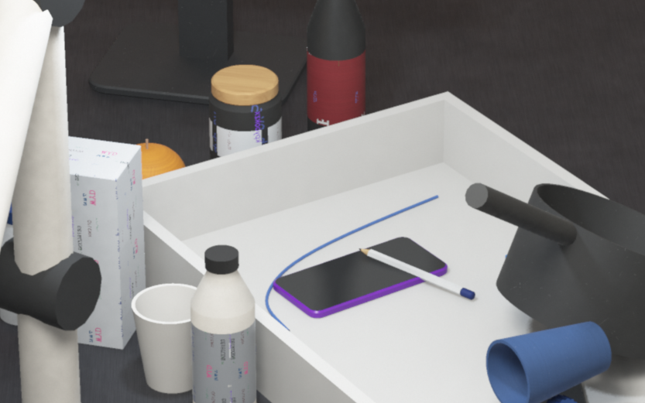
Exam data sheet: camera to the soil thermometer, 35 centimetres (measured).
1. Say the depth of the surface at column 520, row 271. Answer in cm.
275 centimetres
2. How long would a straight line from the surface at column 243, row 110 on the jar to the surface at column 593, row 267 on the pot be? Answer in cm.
48 centimetres
